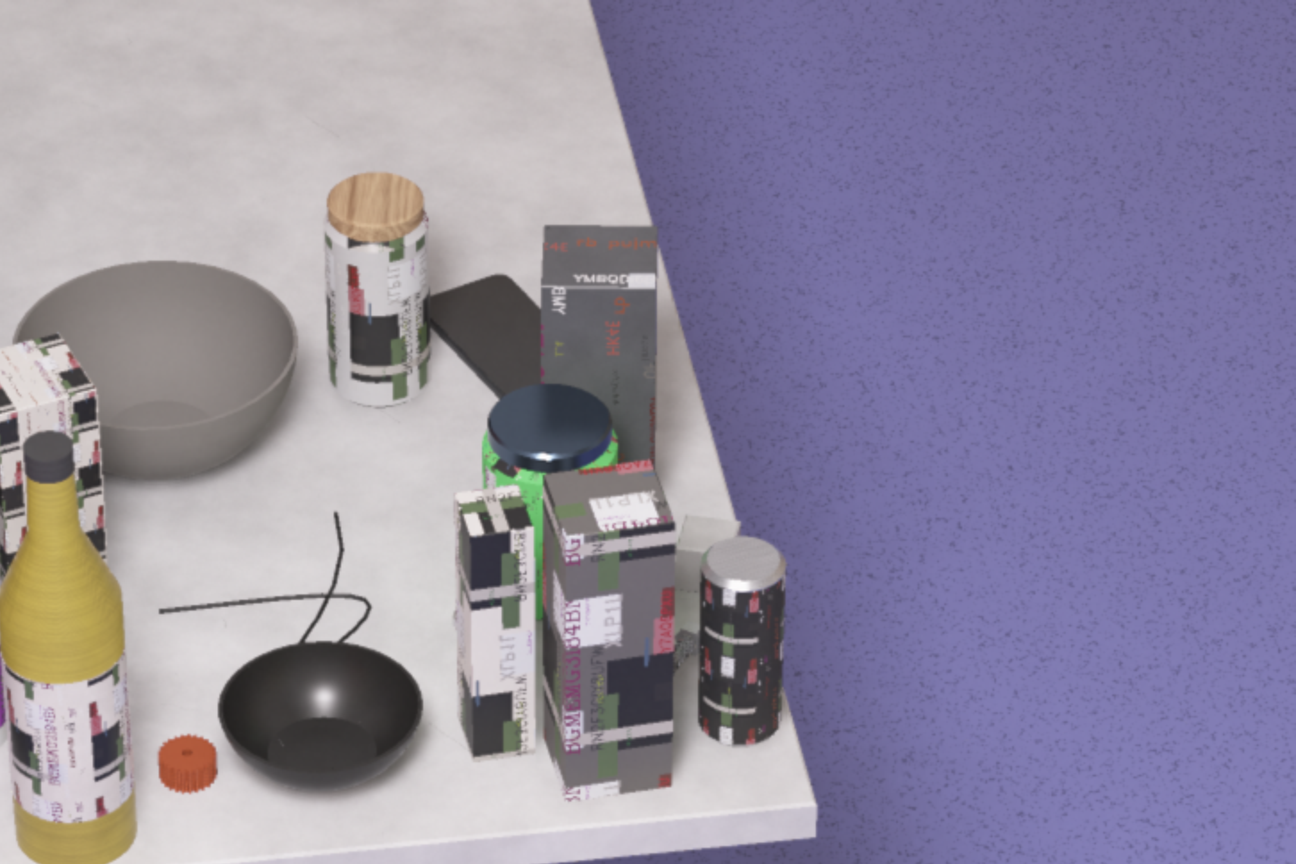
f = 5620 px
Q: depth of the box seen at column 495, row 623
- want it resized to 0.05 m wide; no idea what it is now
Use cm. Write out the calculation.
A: Physical size ≈ 4.6 cm
Edges: (458, 623), (533, 622)
Apparent size = sqrt((533 - 458)^2 + (623 - 622)^2) = 75 px
Depth = focal length * physical size / apparent size = 5620 * 4.6 / 75 = 344.7 cm
